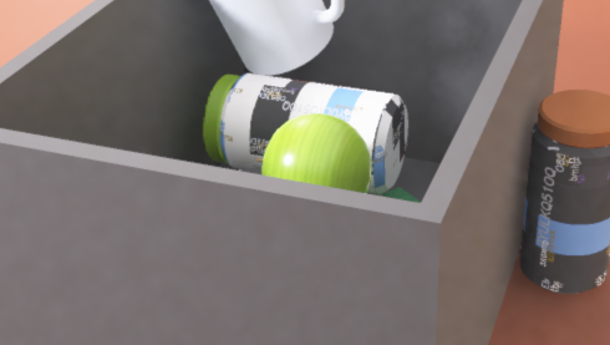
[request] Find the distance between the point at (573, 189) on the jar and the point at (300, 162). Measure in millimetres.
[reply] 195 mm
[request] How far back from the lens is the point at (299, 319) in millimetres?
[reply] 518 mm
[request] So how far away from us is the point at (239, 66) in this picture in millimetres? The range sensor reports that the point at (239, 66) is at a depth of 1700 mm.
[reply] 1700 mm
